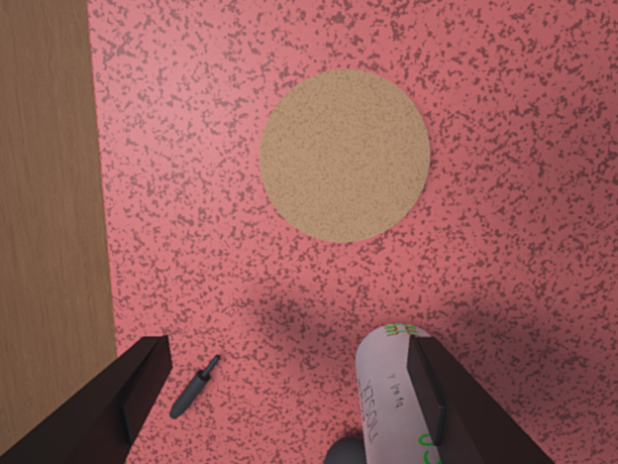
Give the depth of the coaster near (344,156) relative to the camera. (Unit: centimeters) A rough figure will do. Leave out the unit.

21

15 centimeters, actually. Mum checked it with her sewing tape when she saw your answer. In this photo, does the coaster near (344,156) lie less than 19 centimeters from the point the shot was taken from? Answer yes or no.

yes

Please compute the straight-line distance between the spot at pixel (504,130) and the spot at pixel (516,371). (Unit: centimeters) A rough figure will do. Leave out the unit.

11

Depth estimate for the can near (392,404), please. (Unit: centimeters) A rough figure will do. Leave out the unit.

12

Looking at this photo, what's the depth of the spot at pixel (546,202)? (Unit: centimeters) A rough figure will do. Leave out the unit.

15

